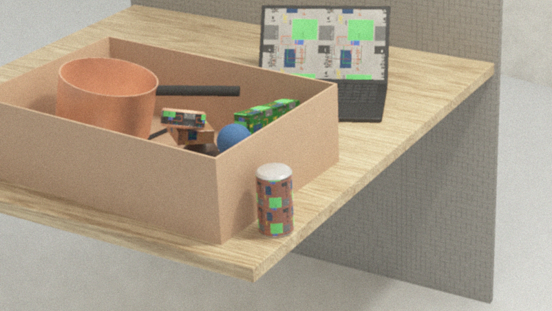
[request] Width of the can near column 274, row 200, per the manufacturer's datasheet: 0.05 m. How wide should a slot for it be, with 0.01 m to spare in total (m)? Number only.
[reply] 0.06
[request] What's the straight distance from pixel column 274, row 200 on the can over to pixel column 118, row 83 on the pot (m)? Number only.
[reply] 0.46
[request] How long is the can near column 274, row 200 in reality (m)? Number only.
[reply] 0.1
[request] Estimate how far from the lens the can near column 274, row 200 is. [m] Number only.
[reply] 1.7
